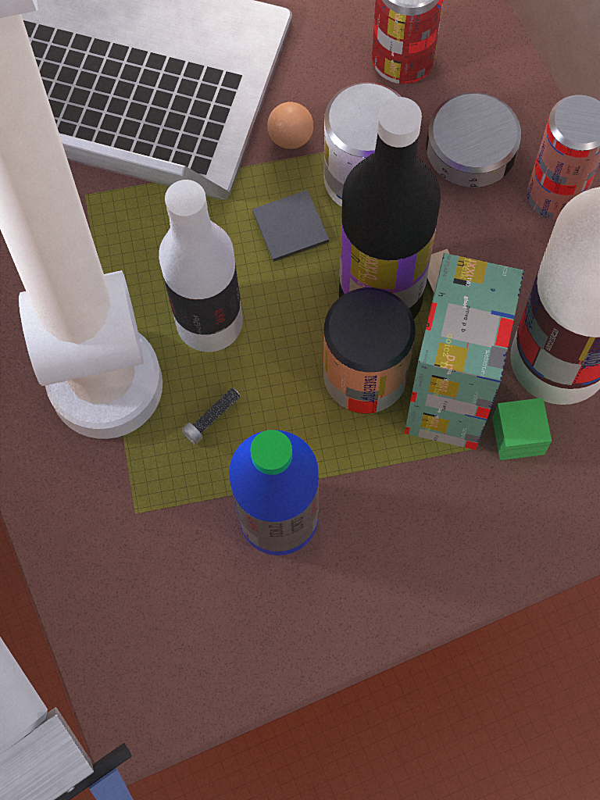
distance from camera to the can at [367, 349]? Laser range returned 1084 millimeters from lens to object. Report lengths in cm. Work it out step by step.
Depth = 108.4 cm (from the question)
No estimate is needed, so the answer is 108.4 cm.
